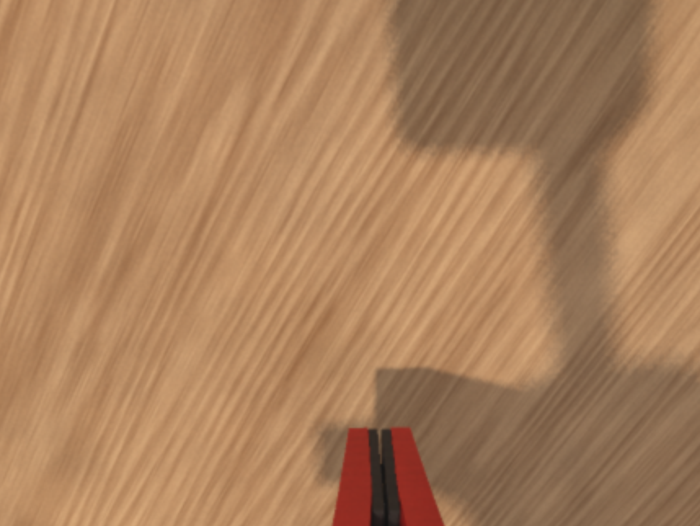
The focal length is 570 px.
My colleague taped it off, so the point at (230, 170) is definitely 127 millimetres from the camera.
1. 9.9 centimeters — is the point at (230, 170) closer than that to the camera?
No
